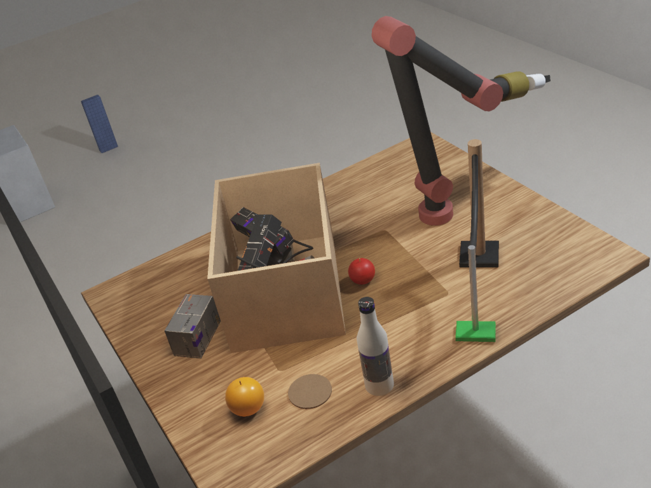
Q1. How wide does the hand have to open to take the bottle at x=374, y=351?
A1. 0.2 feet.

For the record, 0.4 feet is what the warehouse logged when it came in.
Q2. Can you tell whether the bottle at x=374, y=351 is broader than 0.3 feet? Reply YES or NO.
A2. YES.

